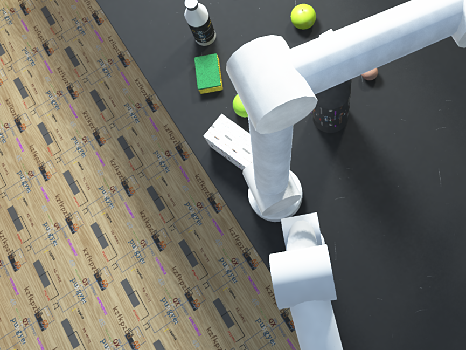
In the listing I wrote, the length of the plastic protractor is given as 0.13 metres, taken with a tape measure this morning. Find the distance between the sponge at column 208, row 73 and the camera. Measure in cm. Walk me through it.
Physical size ≈ 9.3 cm
Edge pixels: (205, 55), (210, 91)
Size in the image = sqrt((210 - 205)^2 + (91 - 55)^2) = 36 px
Focal length ≈ 580 px
Depth = focal length * physical size / size in the image = 580 * 9.3 / 36 = 149.8 cm
